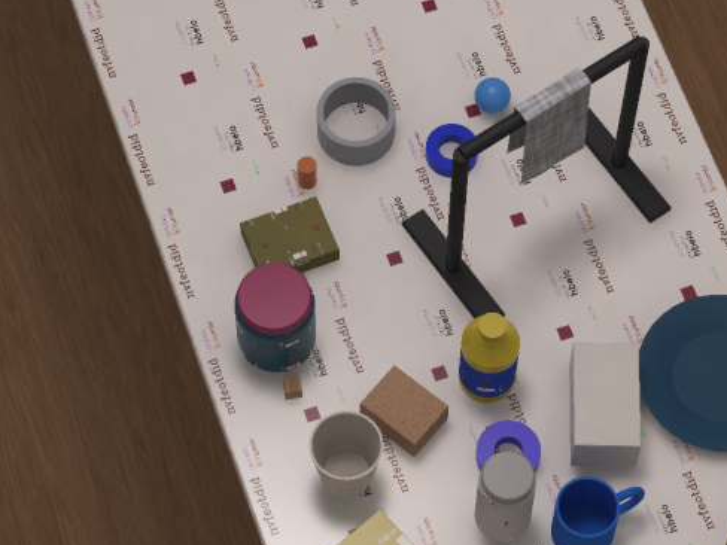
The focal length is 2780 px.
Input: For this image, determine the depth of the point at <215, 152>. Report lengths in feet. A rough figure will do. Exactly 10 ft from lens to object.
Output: 10 ft
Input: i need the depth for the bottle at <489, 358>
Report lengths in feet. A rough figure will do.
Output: 9 ft
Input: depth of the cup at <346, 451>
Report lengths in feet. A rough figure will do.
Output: 9 ft
